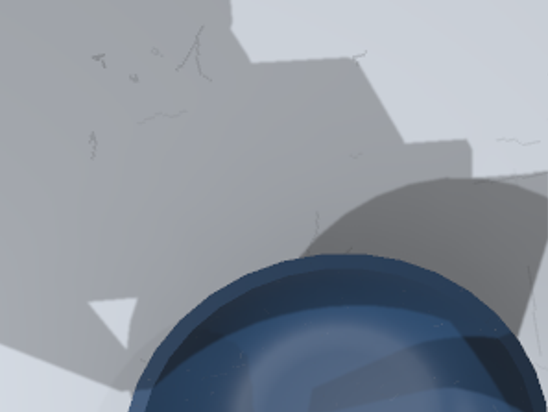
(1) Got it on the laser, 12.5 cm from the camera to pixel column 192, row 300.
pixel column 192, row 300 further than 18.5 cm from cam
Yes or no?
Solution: No
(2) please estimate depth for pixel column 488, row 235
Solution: 12 cm
